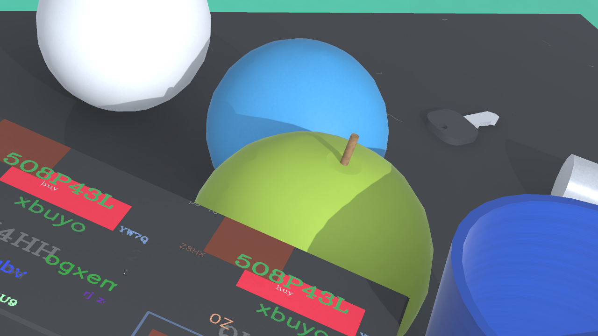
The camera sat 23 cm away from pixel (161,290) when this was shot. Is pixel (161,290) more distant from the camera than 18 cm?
yes
